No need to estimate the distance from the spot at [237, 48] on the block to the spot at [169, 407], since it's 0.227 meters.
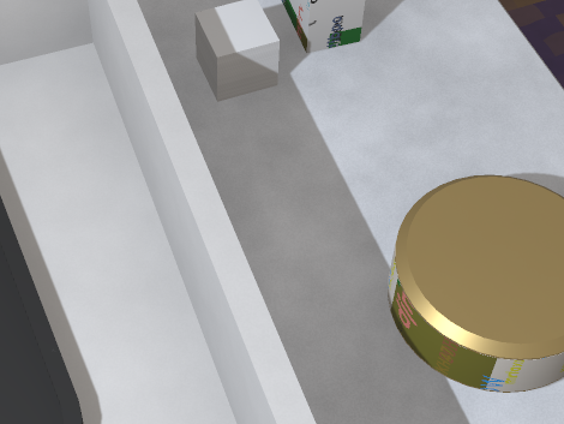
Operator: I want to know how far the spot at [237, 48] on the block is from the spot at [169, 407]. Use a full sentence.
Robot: Taking depth into account, the spot at [237, 48] on the block and the spot at [169, 407] are 0.227 meters apart.
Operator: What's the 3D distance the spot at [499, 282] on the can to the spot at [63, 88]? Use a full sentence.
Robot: Measured in 3D, the distance from the spot at [499, 282] on the can to the spot at [63, 88] is 0.304 meters.
